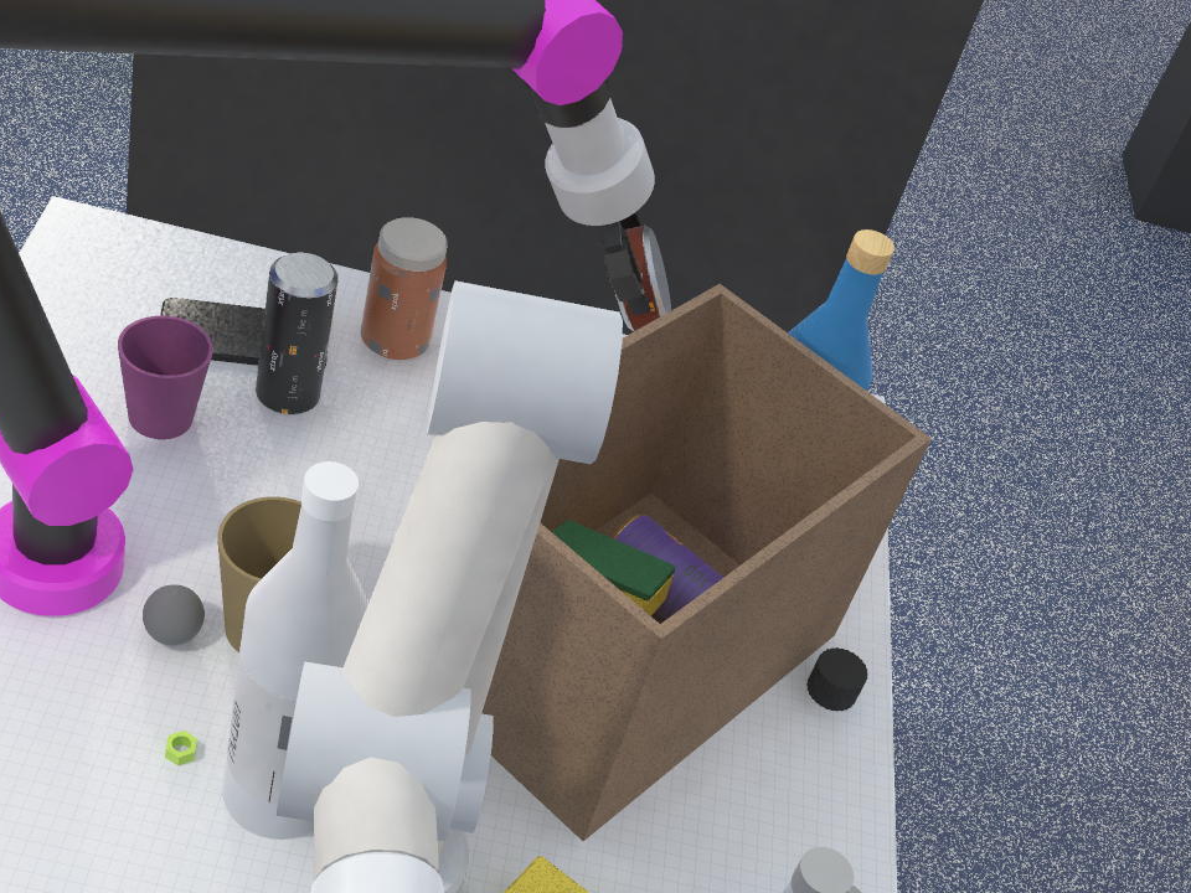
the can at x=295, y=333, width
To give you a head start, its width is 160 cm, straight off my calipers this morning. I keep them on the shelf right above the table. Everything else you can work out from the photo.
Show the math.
160 cm can't be right, so I'll go by the picture.
Distance ≈ 137.6 cm
Opposite edges: (264, 329), (327, 338)
Span in pixels = sqrt((327 - 264)^2 + (338 - 329)^2) = 64 px
Focal length ≈ 1750 px
Actual span = distance * span in pixels / focal length = 137.6 * 64 / 1750 = 5.0 cm
